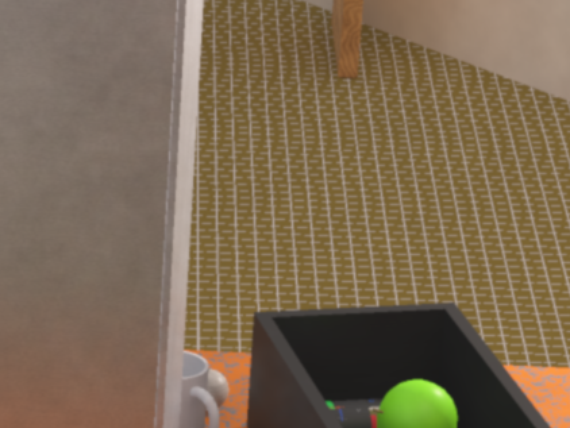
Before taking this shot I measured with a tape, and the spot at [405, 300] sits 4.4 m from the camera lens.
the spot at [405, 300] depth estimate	4.4 m
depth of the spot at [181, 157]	2.3 m
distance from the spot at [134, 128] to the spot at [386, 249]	2.3 m
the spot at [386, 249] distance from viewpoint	4.6 m
